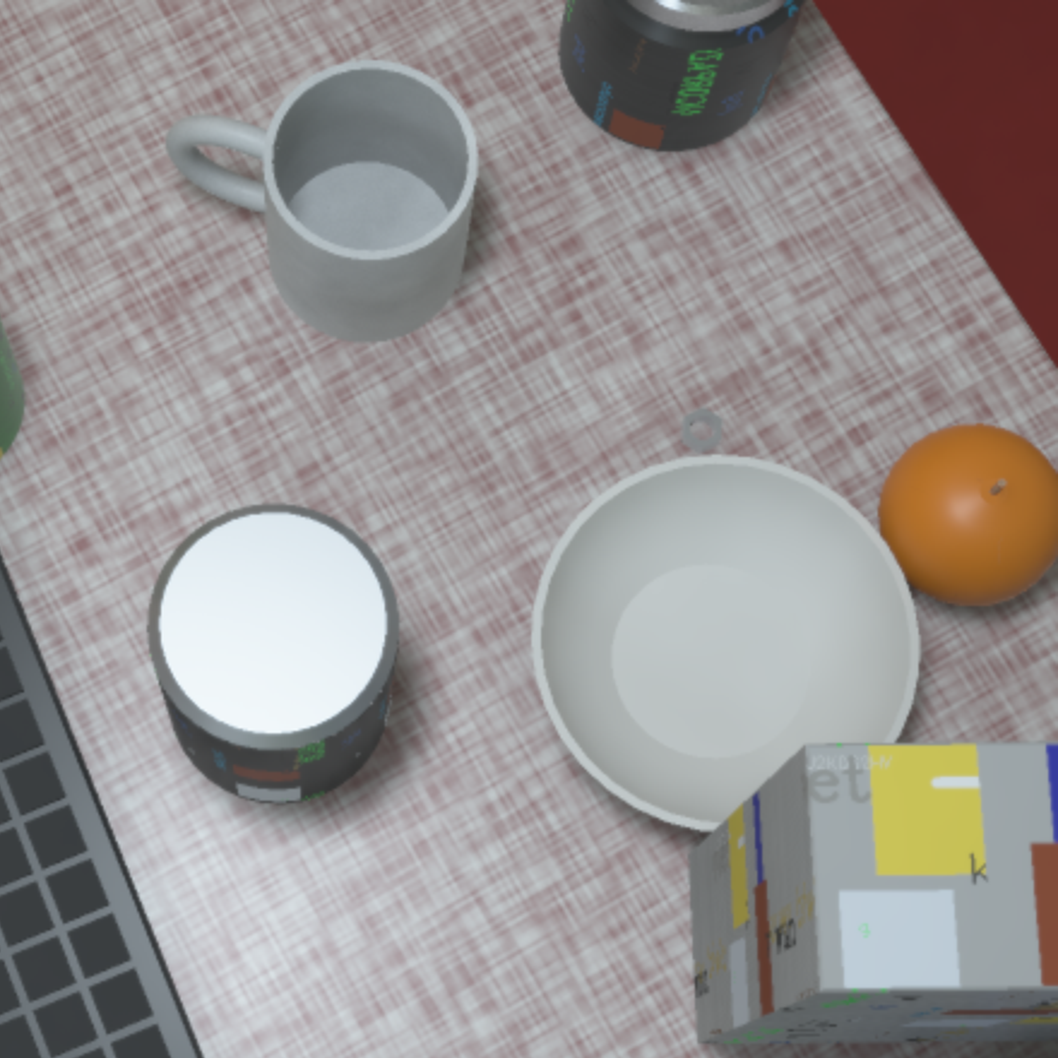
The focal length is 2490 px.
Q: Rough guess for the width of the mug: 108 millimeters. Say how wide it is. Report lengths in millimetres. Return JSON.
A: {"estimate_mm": 80}
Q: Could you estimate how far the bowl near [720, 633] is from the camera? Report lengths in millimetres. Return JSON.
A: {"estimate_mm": 833}
